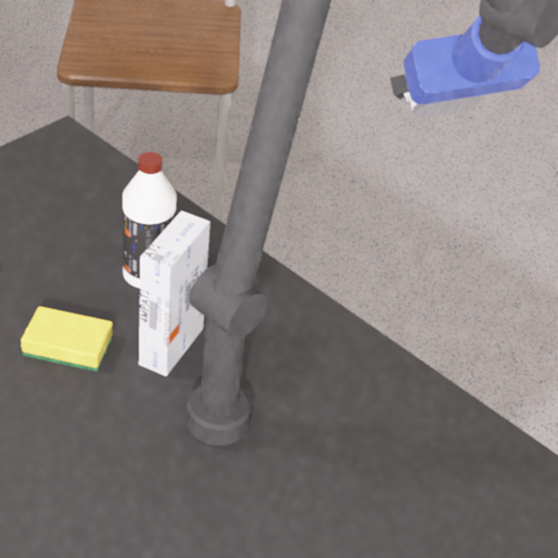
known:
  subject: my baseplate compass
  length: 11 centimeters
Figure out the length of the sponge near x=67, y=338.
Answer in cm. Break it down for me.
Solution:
Depth ~ 137.3 cm
Edge pixels: (27, 330), (107, 347)
Apparent span = sqrt((107 - 27)**2 + (347 - 330)**2) = 82 px
Focal length ~ 1130 px
Actual span = depth * apparent span / focal length = 137.3 * 82 / 1130 = 10.0 cm
